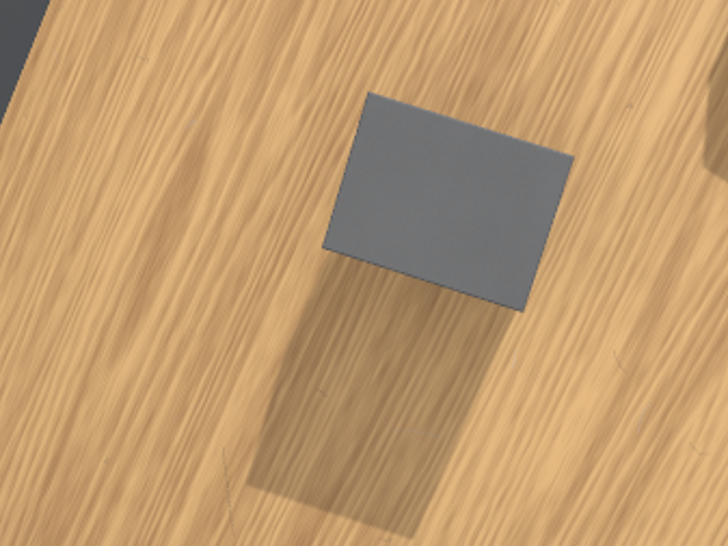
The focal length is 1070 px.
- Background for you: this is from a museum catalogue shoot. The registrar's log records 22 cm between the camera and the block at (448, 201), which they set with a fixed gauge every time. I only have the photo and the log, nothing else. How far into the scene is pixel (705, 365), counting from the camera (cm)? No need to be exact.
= 26
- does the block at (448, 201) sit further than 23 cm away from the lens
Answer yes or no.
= no
